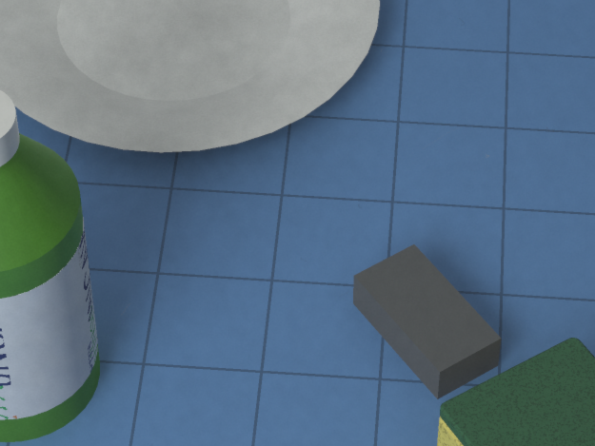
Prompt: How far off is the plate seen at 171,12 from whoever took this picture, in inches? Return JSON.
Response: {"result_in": 38.5}

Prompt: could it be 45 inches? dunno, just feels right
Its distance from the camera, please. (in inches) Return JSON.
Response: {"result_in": 38.5}

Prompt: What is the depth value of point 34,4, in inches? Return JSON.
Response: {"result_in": 38.4}

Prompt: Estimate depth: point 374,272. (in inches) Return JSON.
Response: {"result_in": 33.9}

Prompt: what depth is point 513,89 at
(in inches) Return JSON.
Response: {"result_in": 37.5}

